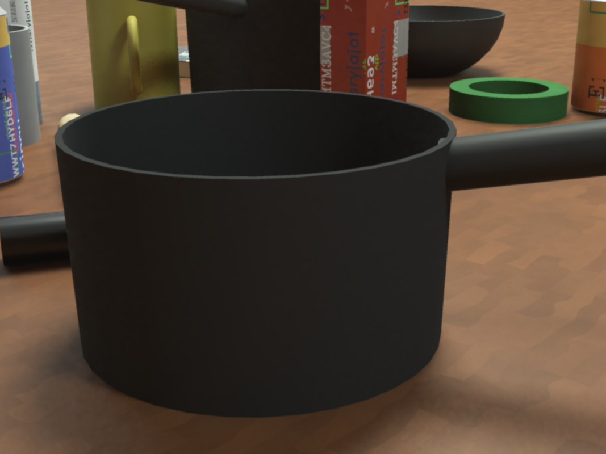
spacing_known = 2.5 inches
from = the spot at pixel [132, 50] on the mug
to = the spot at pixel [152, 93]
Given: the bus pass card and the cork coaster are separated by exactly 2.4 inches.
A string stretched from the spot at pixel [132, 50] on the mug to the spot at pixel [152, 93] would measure 2.5 inches.
